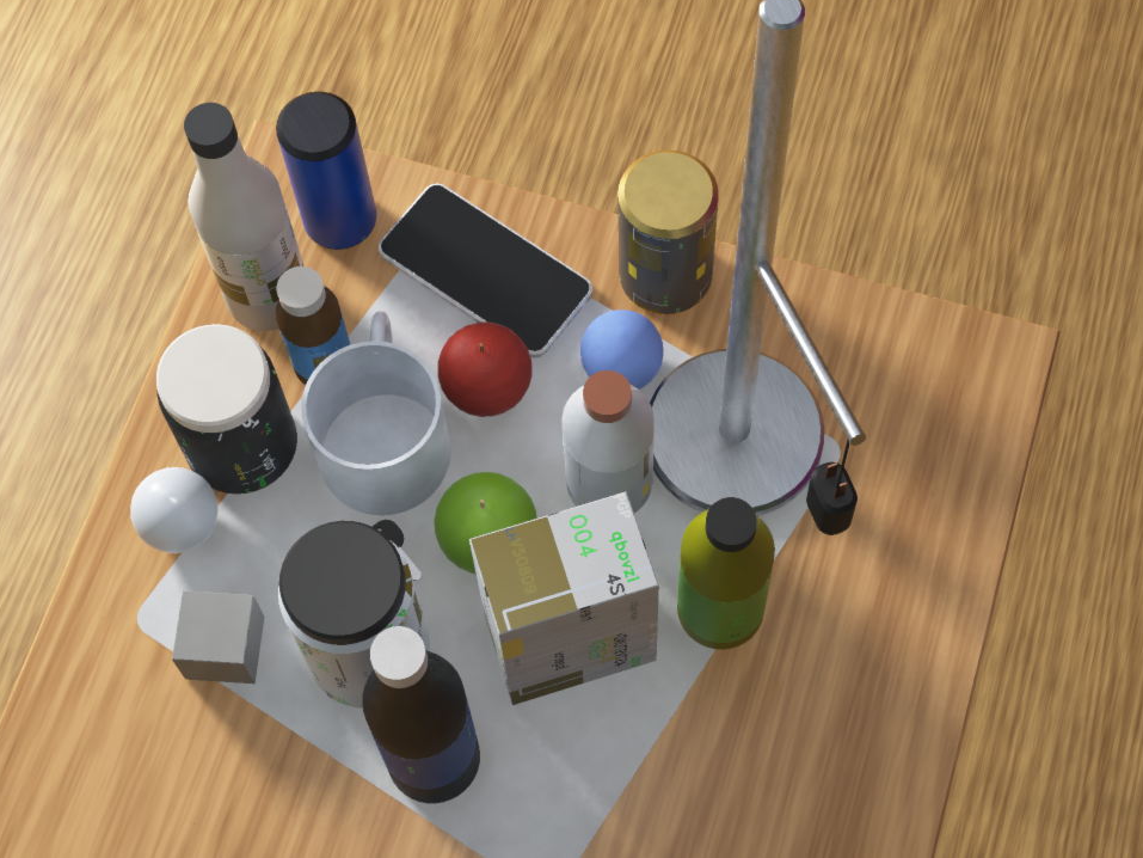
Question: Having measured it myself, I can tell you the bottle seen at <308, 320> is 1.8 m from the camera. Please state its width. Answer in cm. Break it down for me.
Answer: Distance from the camera ≈ 180.0 cm (your figure)
Edges: (280, 332), (340, 312)
Size in the image = √((340 − 280)² + (332 − 312)²) = 63 px
Focal length ≈ 2140 px
Physical size = distance from the camera × size in the image / focal length = 180.0 × 63 / 2140 = 5.3 cm
